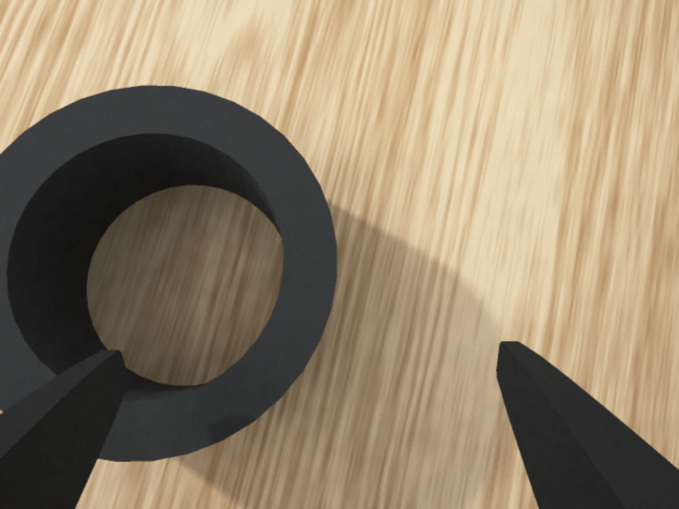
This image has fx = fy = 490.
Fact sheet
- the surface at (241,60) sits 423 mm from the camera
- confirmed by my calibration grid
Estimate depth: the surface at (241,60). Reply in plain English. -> That's 423 mm.
